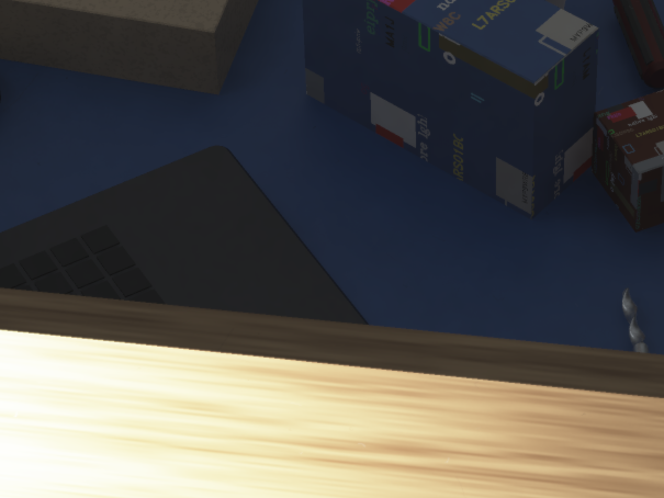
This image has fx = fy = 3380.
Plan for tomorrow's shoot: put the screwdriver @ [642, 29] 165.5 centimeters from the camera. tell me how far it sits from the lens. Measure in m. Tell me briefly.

Around 1.955 metres.

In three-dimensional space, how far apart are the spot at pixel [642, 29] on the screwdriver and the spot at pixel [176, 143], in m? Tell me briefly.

I get 0.278 metres.

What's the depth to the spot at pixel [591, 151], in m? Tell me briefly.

It's roughly 1.898 metres from the lens.

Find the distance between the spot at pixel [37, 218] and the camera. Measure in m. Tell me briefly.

1.873 metres.

